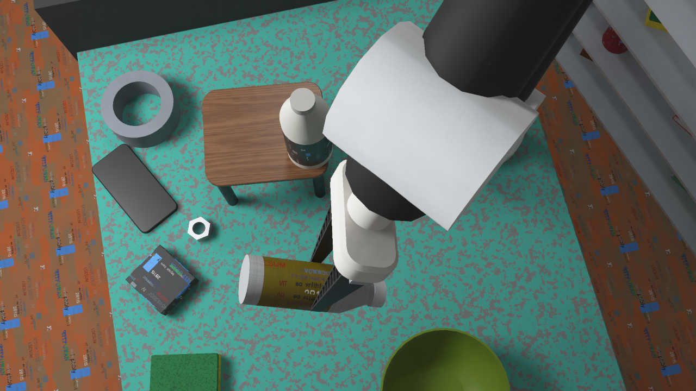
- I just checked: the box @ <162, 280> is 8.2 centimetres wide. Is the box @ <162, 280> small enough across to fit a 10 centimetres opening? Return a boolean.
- true
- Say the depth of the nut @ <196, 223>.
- about 108.4 centimetres
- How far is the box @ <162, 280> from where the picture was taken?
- about 104.3 centimetres
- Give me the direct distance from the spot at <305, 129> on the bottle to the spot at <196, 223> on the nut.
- about 32.1 centimetres
